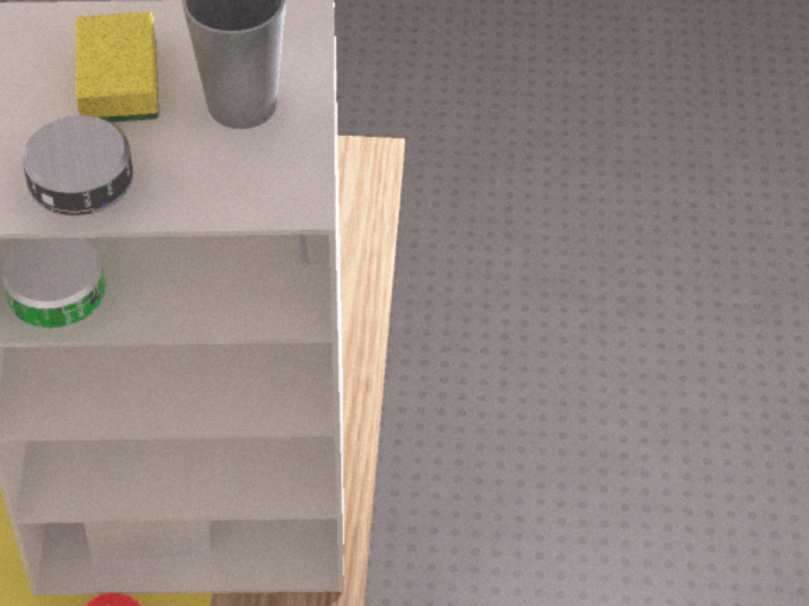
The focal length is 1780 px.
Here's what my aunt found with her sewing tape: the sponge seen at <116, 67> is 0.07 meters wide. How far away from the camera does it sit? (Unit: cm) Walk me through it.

True size ≈ 7.0 cm, as given
Opposite edges: (76, 69), (156, 66)
Size in pixels = √((156 − 76)² + (69 − 66)²) = 80 px
Depth = focal length × true size / size in pixels = 1780 × 7.0 / 80 = 155.8 cm
